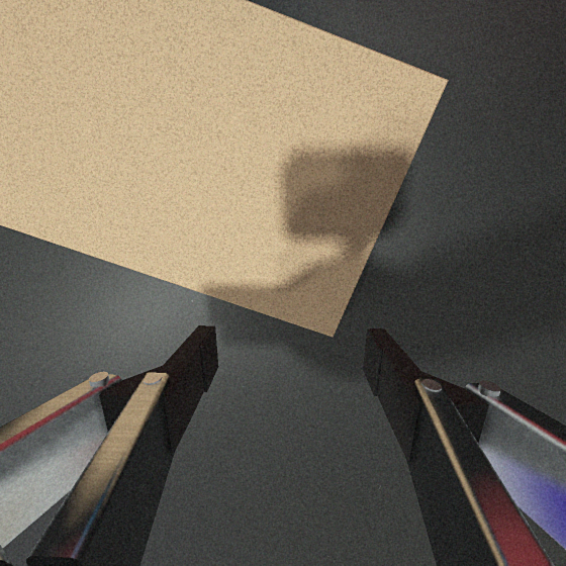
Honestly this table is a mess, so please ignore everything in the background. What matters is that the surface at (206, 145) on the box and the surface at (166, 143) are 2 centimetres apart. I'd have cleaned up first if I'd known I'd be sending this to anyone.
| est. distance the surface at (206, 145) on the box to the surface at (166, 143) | 2 centimetres. |
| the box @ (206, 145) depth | 13 centimetres. |
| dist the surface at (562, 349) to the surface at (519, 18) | 18.8 centimetres. |
